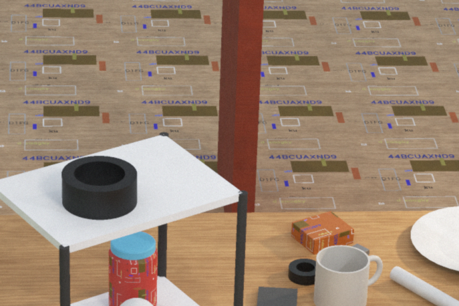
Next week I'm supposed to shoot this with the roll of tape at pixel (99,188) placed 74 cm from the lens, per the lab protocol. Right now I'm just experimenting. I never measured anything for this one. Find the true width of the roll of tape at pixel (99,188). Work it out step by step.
Distance ≈ 289.1 cm
Endpoints: (61, 187), (137, 187)
Apparent size = 137 - 61 = 76 px
Focal length ≈ 1940 px
Physical size = distance · apparent size / focal length = 289.1 · 76 / 1940 = 11.3 cm
